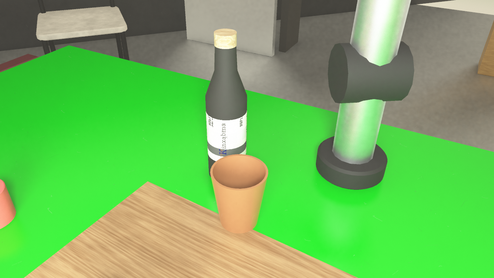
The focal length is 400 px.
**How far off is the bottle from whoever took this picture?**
About 55 centimetres from the camera.

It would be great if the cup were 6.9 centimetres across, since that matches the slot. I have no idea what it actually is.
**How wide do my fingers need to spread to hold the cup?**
Around 6.4 centimetres, I'd say.

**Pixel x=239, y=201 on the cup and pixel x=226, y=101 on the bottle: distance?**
Around 14 centimetres.

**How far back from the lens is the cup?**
Around 49.8 centimetres.

